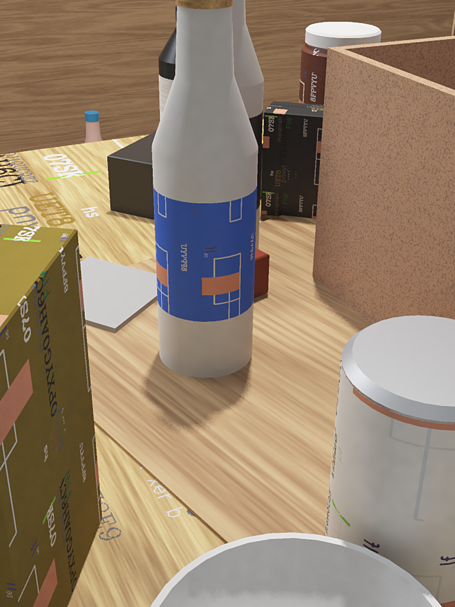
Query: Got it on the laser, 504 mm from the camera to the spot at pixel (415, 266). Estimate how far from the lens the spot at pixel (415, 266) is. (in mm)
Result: 504 mm.
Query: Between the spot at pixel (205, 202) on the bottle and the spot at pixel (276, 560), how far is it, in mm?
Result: It comes to 200 mm.
